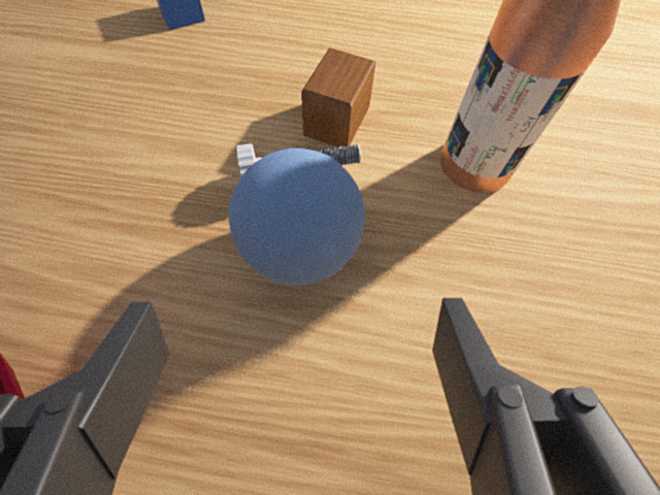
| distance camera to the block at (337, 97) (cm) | 22.5 |
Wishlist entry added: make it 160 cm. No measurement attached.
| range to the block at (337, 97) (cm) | 22.5 |
